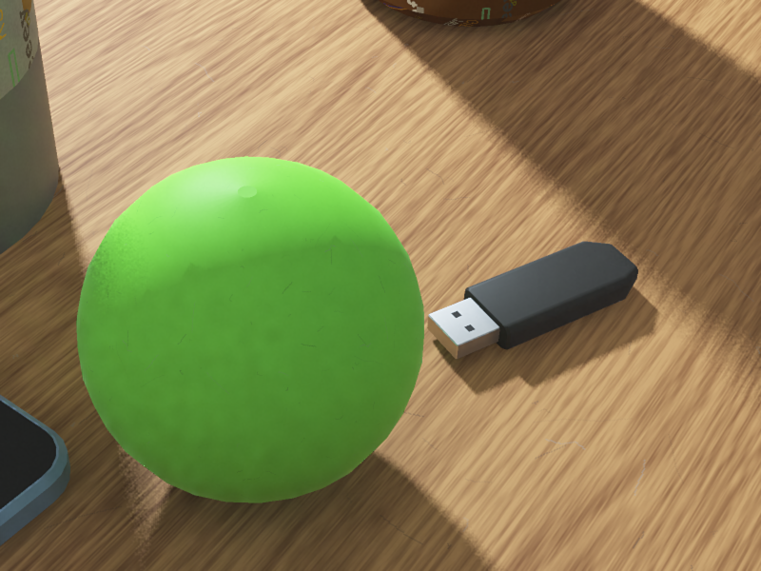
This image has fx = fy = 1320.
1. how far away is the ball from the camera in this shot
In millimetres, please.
223
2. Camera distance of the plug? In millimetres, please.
305
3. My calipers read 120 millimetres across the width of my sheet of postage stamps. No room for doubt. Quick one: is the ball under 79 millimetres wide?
yep
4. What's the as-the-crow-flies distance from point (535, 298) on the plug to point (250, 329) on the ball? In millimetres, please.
100
